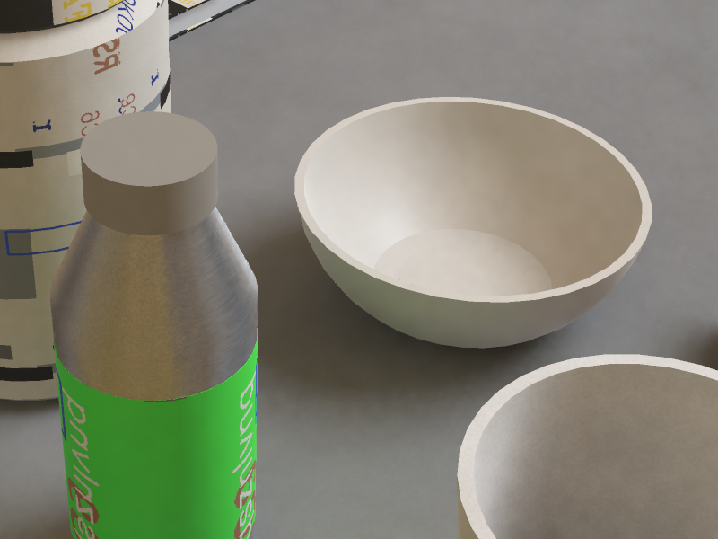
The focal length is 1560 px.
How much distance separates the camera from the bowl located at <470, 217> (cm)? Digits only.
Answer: 54.2
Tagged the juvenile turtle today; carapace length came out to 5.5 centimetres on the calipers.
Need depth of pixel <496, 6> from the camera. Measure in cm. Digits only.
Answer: 68.2
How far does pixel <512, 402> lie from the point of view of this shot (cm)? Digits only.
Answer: 31.1
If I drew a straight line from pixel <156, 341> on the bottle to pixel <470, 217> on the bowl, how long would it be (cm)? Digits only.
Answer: 21.4
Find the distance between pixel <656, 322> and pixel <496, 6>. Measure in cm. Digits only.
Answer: 21.8
